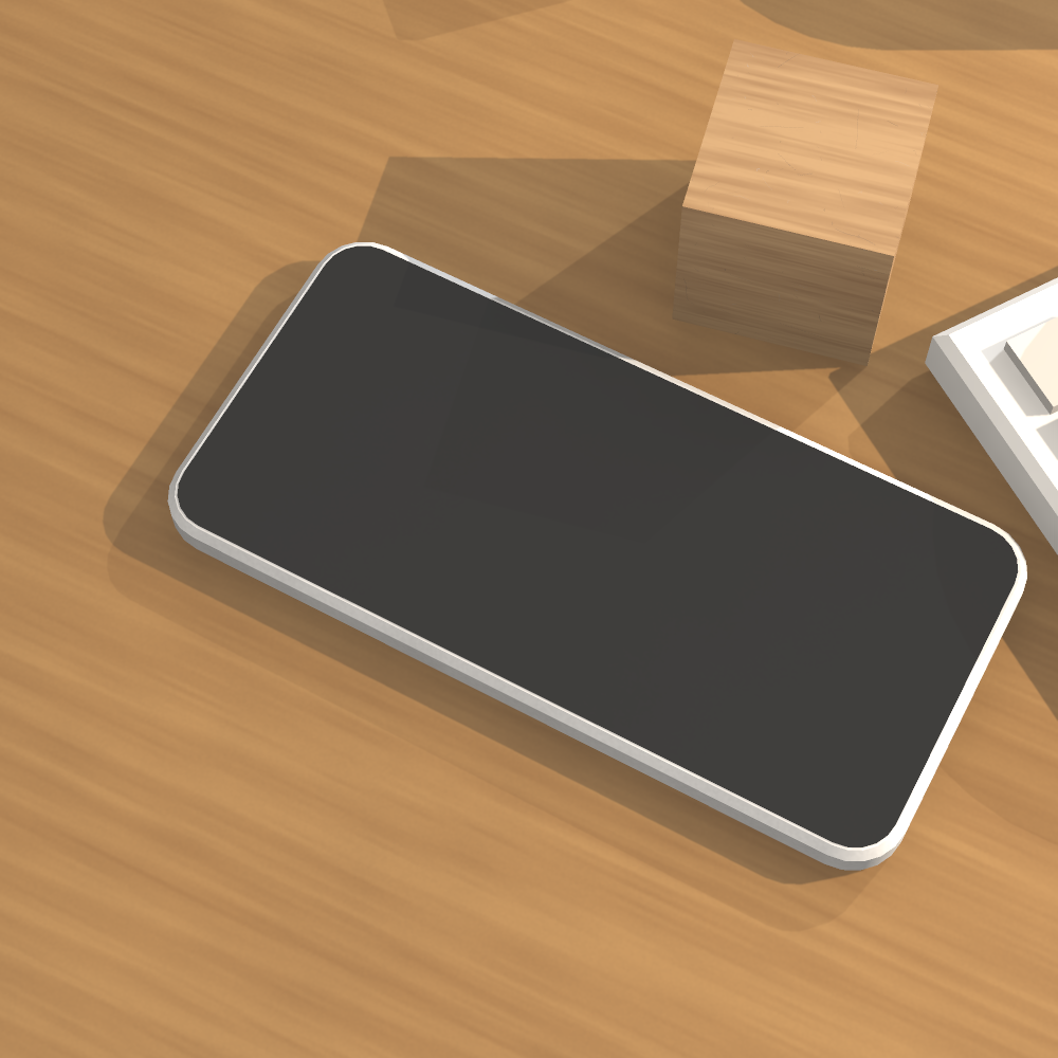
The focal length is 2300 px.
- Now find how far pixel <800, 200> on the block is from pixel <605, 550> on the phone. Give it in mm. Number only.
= 73
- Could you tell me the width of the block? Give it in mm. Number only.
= 40
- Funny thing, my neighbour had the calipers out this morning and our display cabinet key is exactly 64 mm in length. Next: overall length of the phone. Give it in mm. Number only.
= 149
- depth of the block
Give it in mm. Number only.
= 419
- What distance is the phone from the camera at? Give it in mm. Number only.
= 423
